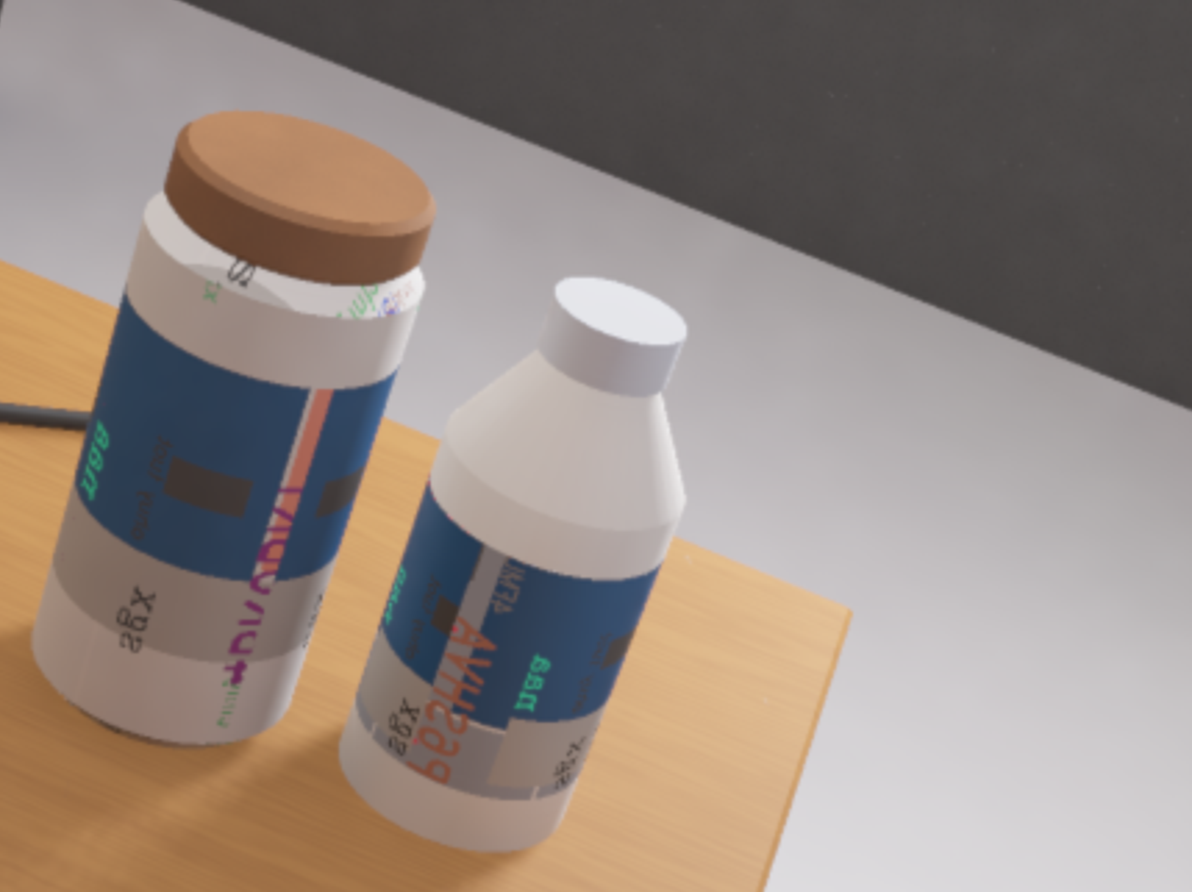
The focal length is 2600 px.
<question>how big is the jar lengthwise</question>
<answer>It's about 143 mm long.</answer>
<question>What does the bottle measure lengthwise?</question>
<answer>133 mm.</answer>
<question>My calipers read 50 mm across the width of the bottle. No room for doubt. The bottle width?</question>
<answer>It's 50 mm.</answer>
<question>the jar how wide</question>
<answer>55 mm wide.</answer>
